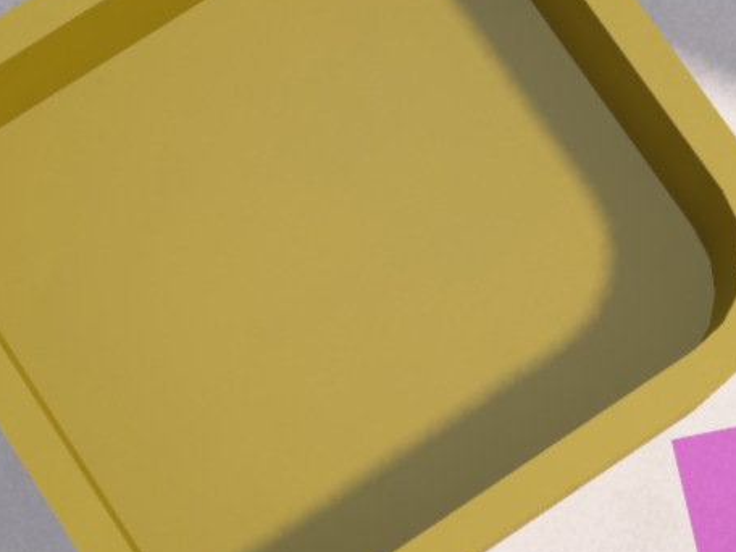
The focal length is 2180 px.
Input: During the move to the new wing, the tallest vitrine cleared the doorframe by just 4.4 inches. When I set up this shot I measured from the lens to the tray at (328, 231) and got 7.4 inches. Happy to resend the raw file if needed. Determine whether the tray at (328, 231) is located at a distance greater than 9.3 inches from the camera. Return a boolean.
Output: false
